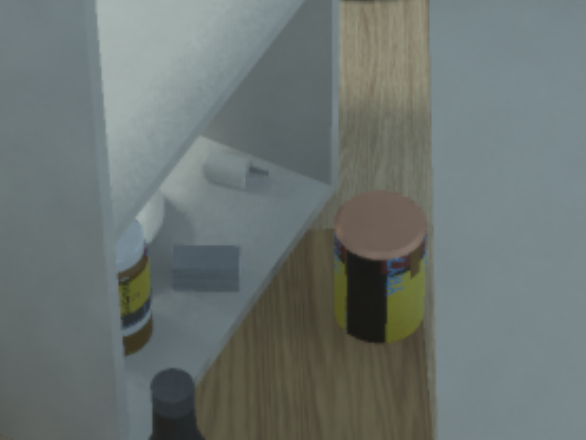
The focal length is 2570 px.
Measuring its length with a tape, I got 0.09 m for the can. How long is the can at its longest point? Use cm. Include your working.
Physical size = 9.0 cm (from the question)
There's nothing to calculate: the length is 9.0 cm.
